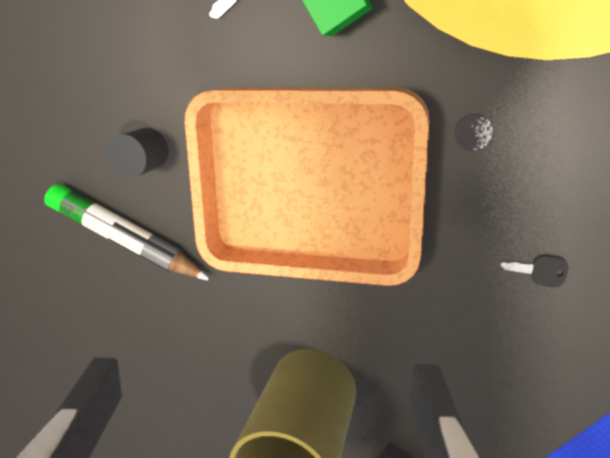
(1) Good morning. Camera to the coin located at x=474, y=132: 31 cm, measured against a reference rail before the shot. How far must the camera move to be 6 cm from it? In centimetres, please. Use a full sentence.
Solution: That would be 25 cm.
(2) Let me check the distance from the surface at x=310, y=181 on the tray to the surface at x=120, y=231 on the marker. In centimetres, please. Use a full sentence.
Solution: Measured in 3D, the distance from the surface at x=310, y=181 on the tray to the surface at x=120, y=231 on the marker is 14.5 cm.
